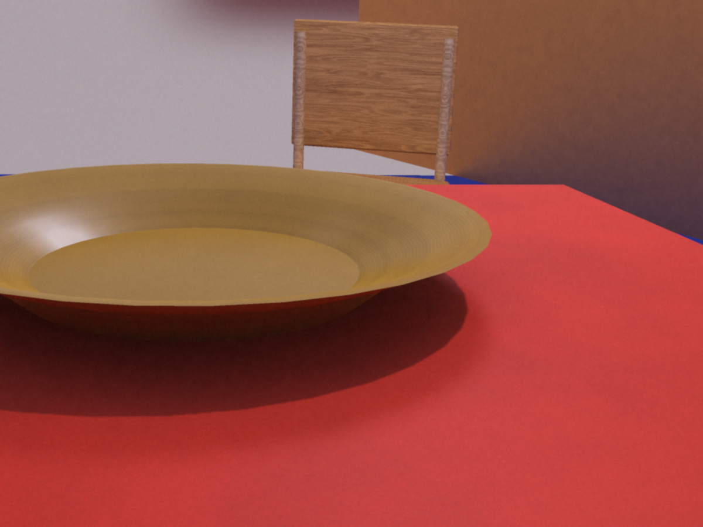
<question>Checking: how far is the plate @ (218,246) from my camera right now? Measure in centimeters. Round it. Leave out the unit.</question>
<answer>26</answer>
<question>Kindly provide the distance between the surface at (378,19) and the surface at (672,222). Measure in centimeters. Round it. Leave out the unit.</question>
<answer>245</answer>
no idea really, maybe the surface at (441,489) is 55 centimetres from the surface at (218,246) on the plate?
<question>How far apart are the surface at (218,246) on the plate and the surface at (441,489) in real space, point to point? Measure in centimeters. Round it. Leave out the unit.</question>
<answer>14</answer>
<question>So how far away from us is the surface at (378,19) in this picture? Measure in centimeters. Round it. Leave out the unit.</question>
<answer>544</answer>
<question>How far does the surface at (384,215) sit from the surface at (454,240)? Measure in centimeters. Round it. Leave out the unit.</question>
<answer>5</answer>
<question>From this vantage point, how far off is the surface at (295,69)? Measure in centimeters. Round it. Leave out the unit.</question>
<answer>224</answer>
